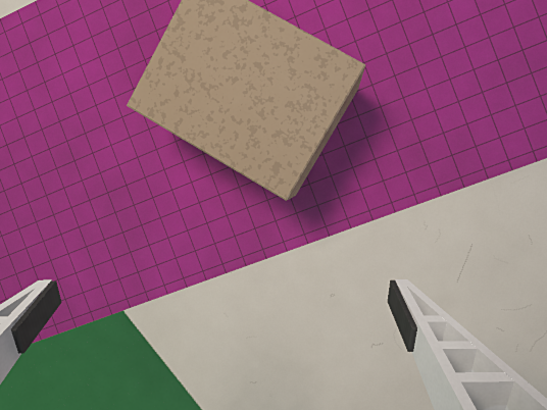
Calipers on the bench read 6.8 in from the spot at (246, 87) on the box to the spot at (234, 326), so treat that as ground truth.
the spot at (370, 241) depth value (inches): 11.1
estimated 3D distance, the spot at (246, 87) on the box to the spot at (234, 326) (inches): 6.8
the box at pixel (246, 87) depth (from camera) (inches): 8.8
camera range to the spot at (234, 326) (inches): 11.9
